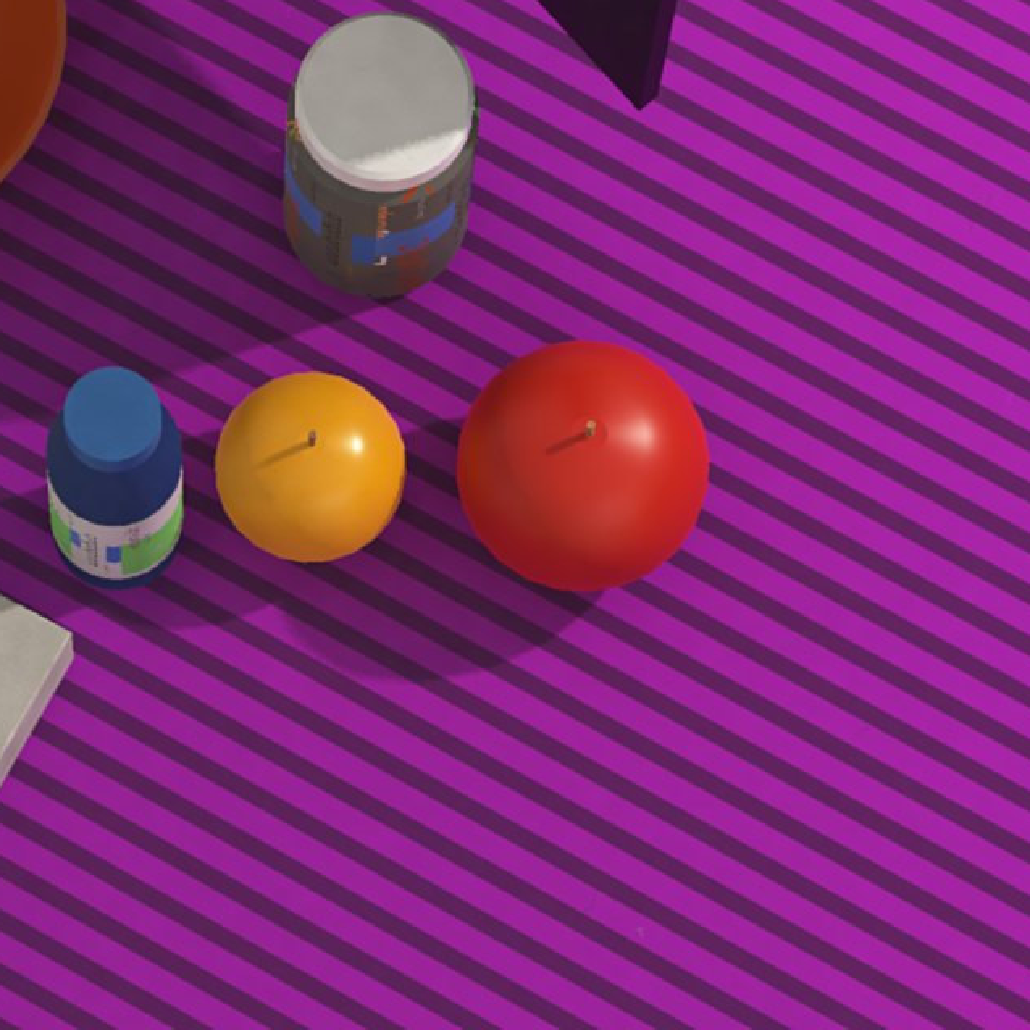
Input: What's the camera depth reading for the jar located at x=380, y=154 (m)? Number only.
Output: 2.05
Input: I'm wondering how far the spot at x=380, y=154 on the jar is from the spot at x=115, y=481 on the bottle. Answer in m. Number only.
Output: 0.13
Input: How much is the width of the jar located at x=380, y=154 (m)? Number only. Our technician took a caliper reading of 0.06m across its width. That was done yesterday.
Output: 0.06
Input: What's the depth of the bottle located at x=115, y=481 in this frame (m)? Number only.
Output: 2.08
